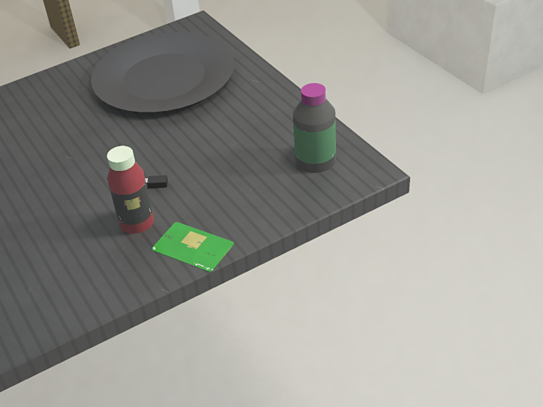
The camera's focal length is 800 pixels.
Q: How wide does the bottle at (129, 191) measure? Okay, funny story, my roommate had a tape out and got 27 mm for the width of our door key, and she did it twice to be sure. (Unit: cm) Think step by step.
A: Distance from the camera ≈ 95.0 cm
Opposite edges: (111, 194), (145, 185)
Size in pixels = sqrt((145 - 111)^2 + (194 - 185)^2) = 35 px
Physical size = distance from the camera * size in pixels / focal length = 95.0 * 35 / 800 = 4.2 cm
